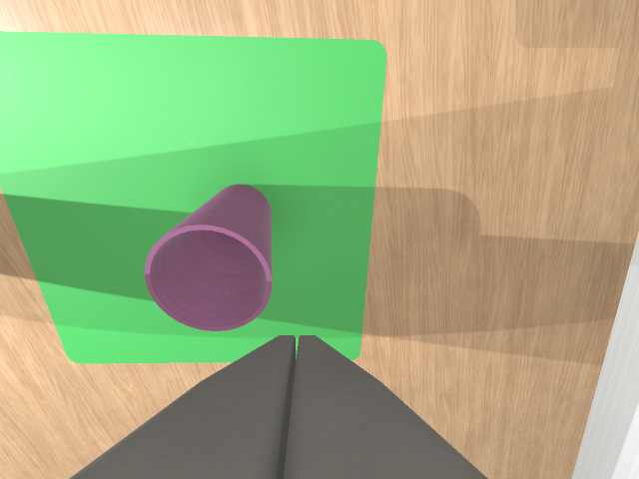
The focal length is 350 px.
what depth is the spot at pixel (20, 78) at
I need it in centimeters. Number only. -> 24.6
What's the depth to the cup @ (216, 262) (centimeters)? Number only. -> 26.2
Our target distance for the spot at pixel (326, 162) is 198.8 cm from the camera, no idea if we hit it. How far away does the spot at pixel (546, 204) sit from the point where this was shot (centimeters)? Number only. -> 29.9
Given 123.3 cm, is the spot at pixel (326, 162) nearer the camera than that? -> yes
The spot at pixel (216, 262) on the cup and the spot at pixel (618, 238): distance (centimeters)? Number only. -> 35.3
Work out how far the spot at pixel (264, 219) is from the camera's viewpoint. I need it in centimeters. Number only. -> 24.1
